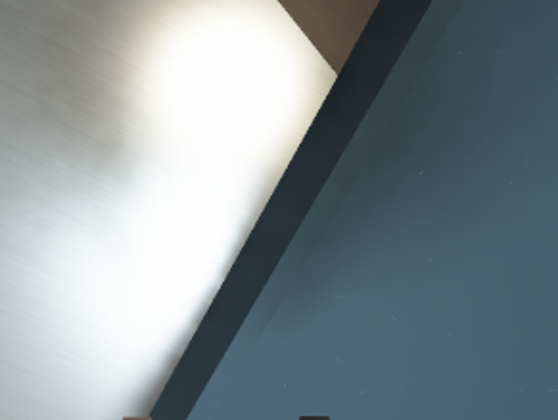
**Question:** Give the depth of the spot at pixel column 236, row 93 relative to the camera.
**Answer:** approx. 11.5 cm

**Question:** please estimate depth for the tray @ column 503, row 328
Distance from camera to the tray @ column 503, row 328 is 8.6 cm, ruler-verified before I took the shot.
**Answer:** 8.6 cm

